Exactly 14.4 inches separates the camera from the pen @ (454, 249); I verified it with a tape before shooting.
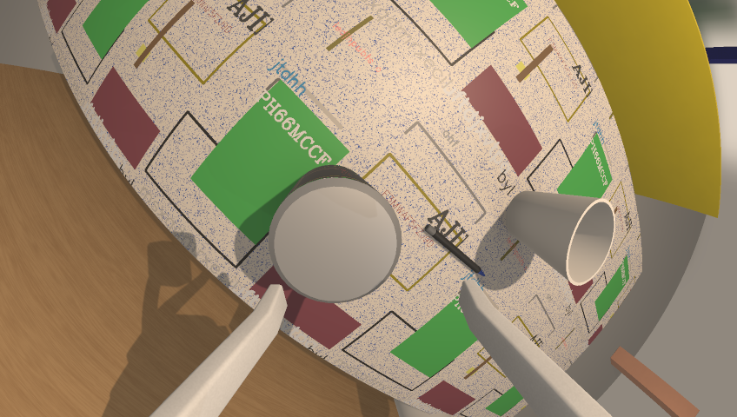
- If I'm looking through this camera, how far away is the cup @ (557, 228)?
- 10.3 inches.
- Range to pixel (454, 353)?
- 17.1 inches.
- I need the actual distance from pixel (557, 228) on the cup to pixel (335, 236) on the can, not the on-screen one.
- 10.1 inches.
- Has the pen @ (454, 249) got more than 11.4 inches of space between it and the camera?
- Yes.
